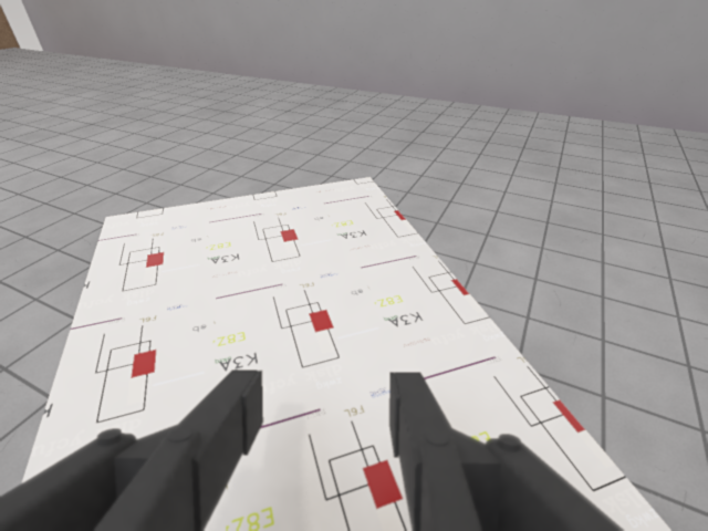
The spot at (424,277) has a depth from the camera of 23.7 centimeters.
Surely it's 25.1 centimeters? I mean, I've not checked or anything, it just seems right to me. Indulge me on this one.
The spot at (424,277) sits 23.7 centimeters from the camera.
